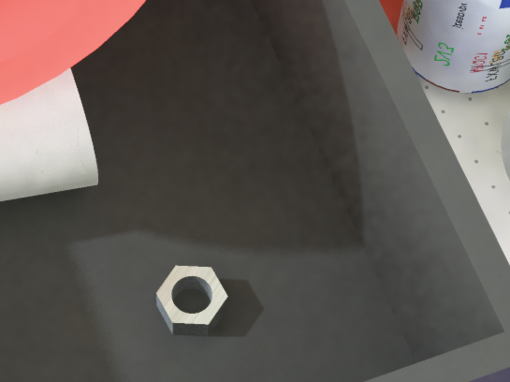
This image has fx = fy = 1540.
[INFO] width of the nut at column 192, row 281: 2.9 centimetres
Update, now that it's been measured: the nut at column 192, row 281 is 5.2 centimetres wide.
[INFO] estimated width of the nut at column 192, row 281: 5.2 centimetres
